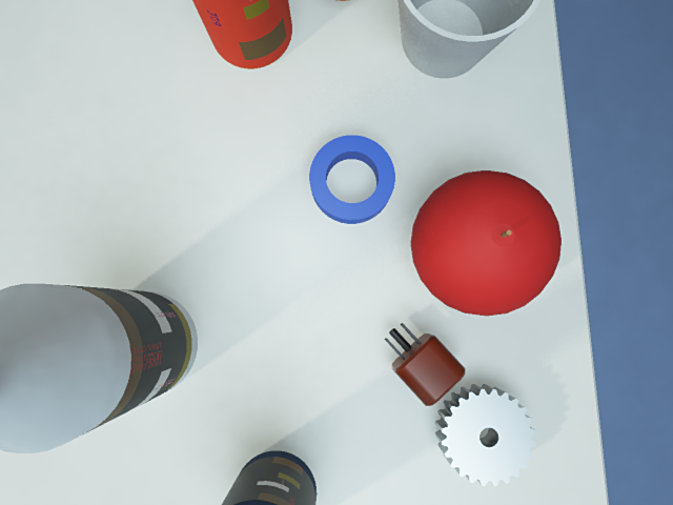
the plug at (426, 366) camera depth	32.3 centimetres.
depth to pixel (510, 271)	29.2 centimetres.
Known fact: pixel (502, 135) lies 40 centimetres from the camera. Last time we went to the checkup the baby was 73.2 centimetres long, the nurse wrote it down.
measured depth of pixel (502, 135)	40 centimetres.
